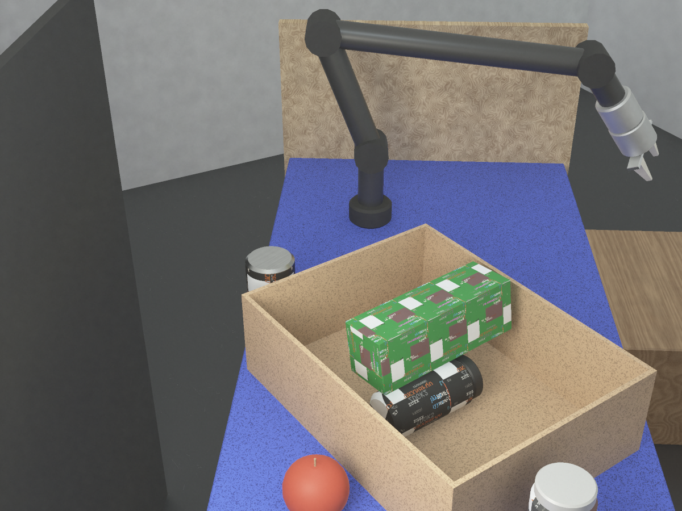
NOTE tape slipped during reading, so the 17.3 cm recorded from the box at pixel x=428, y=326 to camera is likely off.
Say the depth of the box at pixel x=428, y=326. 108.3 cm
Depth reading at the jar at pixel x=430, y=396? 109.2 cm
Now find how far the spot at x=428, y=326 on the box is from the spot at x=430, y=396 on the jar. 8.3 cm
